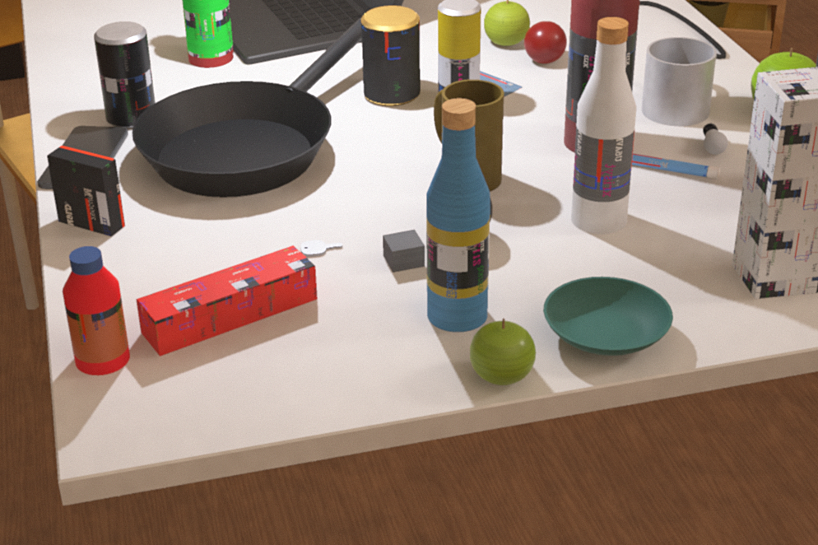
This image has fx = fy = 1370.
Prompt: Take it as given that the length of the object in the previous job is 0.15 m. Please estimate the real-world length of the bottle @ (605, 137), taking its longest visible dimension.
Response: 0.24 m

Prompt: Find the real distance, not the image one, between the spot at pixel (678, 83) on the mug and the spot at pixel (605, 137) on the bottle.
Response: 0.28 m

